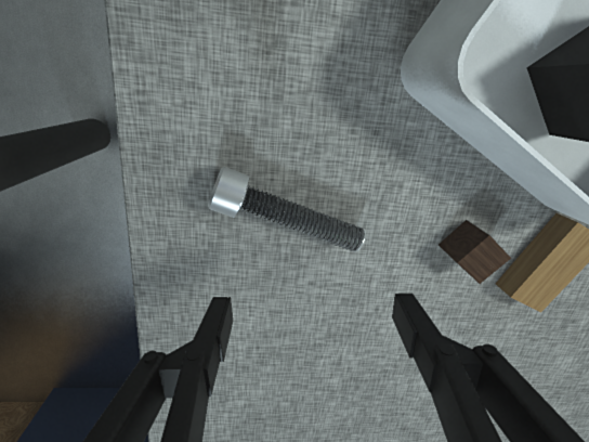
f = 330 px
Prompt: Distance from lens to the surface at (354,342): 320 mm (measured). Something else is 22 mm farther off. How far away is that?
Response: 342 mm

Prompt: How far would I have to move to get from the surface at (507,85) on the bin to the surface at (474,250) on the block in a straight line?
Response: 122 mm

